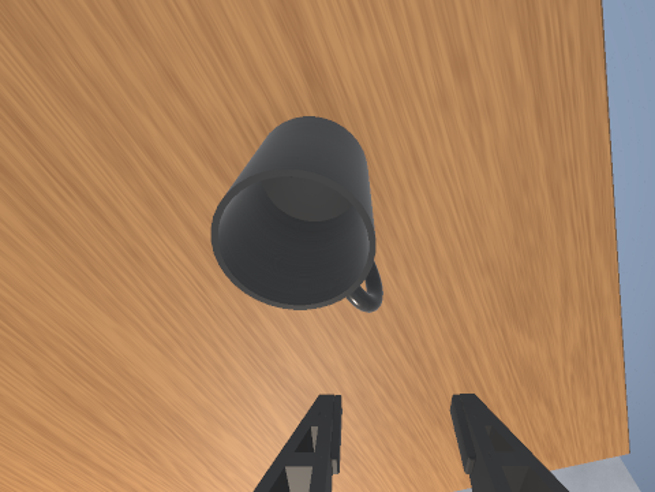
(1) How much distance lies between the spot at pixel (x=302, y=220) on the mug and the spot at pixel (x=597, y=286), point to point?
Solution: The 3D distance between the spot at pixel (x=302, y=220) on the mug and the spot at pixel (x=597, y=286) comes to 22.9 cm.
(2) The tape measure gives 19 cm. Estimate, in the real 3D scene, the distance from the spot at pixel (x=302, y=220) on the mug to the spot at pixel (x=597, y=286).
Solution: Straight-line distance, the spot at pixel (x=302, y=220) on the mug to the spot at pixel (x=597, y=286): 19 cm.
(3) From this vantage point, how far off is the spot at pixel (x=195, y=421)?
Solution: Measured from the camera, the spot at pixel (x=195, y=421) is 31.5 cm away.
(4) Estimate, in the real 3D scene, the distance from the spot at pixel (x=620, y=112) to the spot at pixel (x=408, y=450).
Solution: A string stretched from the spot at pixel (x=620, y=112) to the spot at pixel (x=408, y=450) would measure 101.1 cm.
